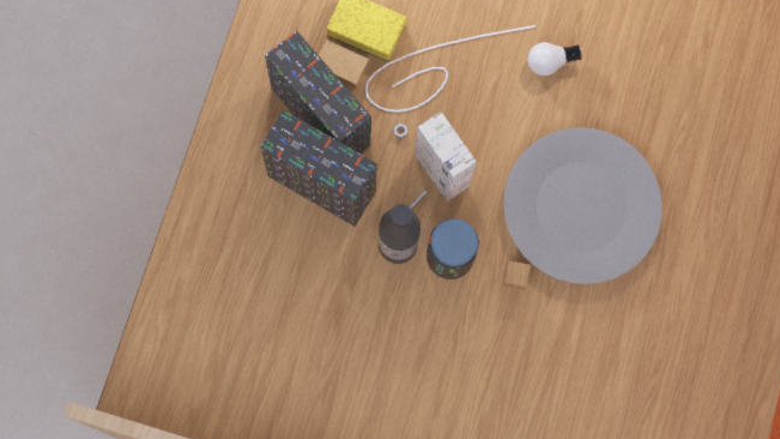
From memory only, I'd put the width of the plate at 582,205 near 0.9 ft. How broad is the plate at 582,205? 0.8 ft
